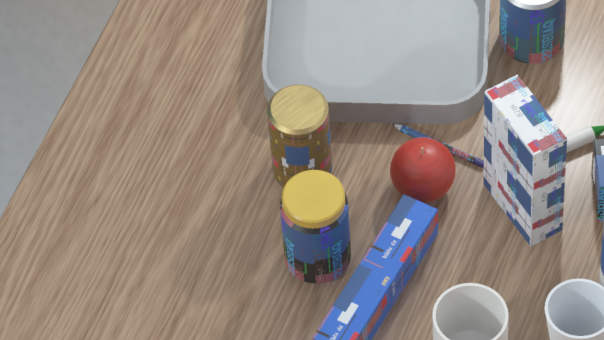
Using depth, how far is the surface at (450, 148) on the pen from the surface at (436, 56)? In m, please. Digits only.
0.13
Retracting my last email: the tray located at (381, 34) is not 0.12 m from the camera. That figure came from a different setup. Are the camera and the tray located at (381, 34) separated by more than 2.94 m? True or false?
true
